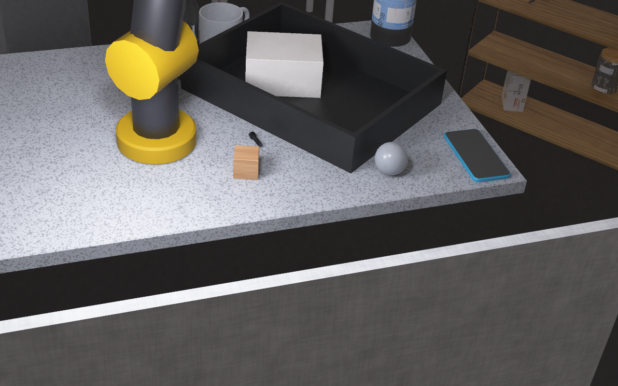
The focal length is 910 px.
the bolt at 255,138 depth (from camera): 5.2 ft
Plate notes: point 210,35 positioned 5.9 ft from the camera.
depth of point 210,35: 5.9 ft
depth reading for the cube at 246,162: 4.9 ft
